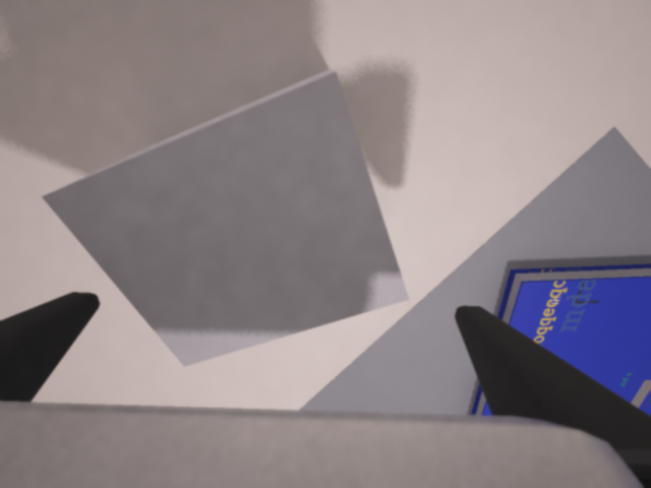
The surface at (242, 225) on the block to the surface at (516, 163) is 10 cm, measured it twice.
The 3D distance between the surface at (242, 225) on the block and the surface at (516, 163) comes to 10 cm.
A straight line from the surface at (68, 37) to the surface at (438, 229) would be 14 cm long.
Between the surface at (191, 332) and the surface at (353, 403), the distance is 12 cm.
